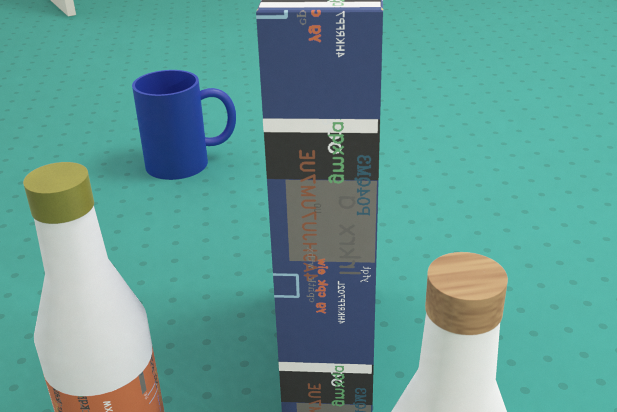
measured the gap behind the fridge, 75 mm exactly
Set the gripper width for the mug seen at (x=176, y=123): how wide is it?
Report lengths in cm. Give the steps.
Distance ~ 81.1 cm
Edges: (139, 129), (235, 114)
Apparent size = sqrt((235 - 139)**2 + (129 - 114)**2) = 97 px
Focal length ~ 750 px
Real size = distance * apparent size / focal length = 81.1 * 97 / 750 = 10.5 cm
